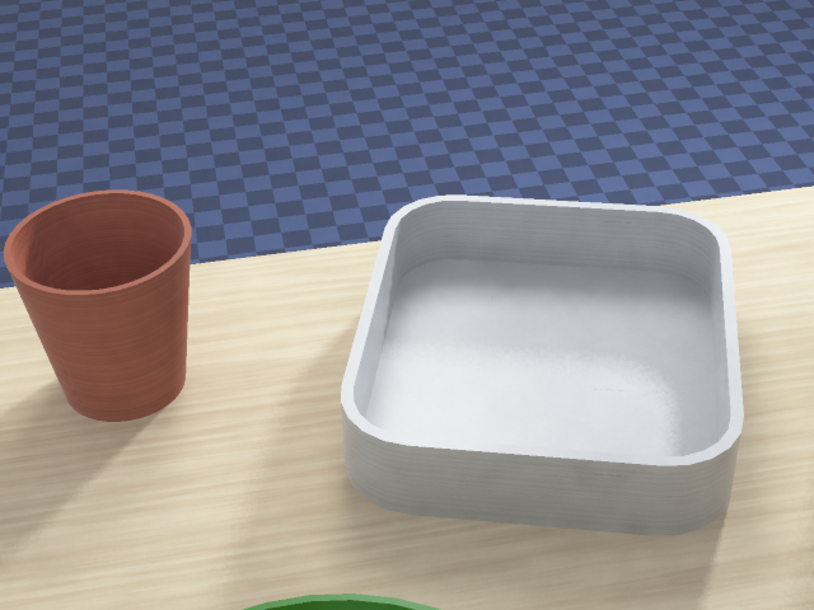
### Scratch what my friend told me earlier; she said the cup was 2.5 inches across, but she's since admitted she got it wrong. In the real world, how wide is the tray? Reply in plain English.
I'd put it at 6.6 inches.

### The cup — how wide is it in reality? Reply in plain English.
2.8 inches or so.

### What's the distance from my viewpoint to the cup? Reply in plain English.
Depth: 23.2 inches.

